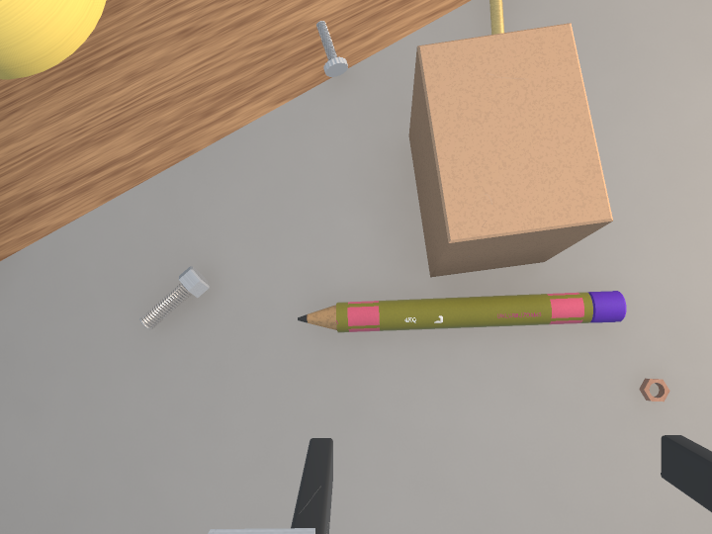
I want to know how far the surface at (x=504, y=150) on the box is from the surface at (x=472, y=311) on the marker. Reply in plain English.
That's roughly 82 mm.

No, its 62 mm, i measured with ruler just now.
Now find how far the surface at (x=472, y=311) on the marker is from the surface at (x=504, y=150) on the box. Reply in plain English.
That's given as 62 mm.

